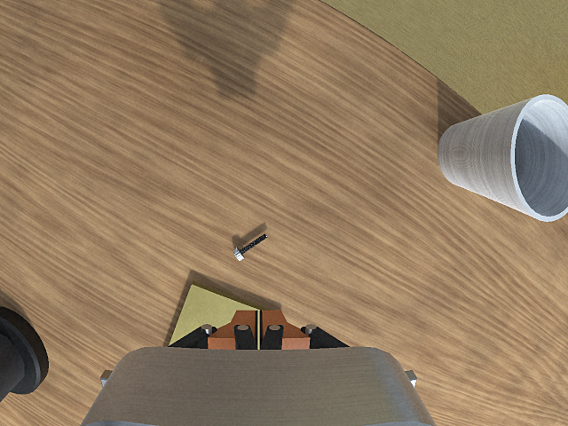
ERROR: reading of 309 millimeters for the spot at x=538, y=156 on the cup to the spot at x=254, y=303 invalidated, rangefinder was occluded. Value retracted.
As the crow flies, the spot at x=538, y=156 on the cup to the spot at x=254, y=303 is 238 millimeters.
